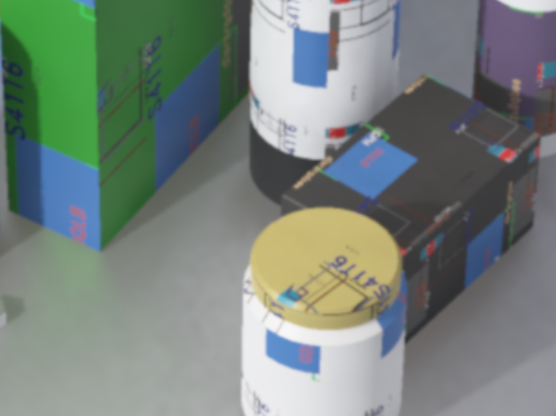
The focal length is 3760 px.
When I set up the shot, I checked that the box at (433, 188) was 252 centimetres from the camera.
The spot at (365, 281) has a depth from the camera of 238 centimetres.
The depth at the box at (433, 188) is 252 centimetres.
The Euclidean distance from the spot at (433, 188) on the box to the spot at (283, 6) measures 16 centimetres.
